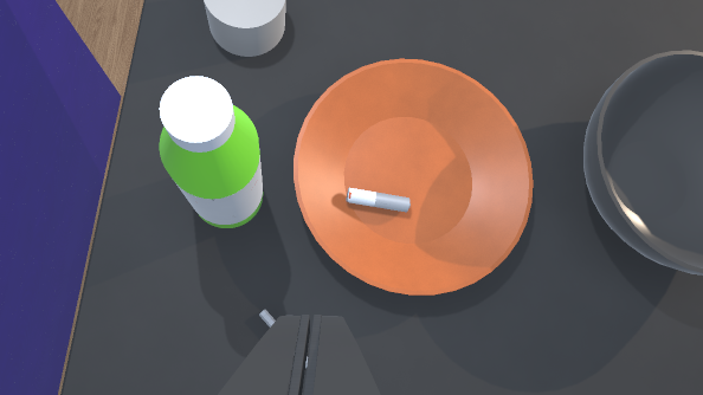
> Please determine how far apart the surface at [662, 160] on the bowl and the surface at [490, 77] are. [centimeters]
15 centimetres.
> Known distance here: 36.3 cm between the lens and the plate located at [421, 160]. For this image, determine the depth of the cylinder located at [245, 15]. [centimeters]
33.2 centimetres.
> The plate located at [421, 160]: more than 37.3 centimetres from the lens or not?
No.
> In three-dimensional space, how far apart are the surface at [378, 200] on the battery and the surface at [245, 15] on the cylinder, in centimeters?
14.4 centimetres.
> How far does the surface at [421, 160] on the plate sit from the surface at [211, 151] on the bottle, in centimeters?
18 centimetres.
